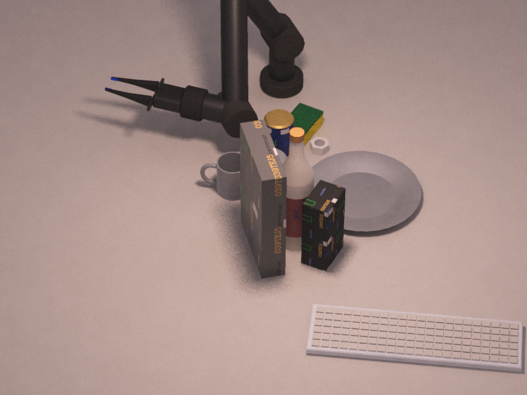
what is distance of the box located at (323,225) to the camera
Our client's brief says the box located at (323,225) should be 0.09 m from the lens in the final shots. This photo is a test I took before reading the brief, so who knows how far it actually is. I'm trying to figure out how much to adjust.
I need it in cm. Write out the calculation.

Real span: about 19.1 cm
Edges: (320, 269), (324, 181)
Span in pixels = sqrt((324 - 320)^2 + (269 - 181)^2) = 88 px
Focal length: about 1850 px
Depth = focal length * real span / span in pixels = 1850 * 19.1 / 88 = 401.5 cm
